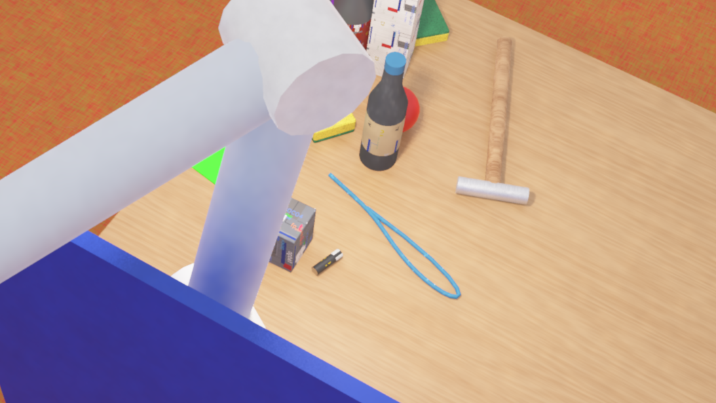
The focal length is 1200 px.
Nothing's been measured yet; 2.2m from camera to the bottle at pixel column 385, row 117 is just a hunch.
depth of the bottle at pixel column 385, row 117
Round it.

roughly 1.8m

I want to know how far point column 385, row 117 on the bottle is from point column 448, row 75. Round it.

roughly 0.3m

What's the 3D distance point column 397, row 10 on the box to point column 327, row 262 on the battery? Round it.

roughly 0.4m

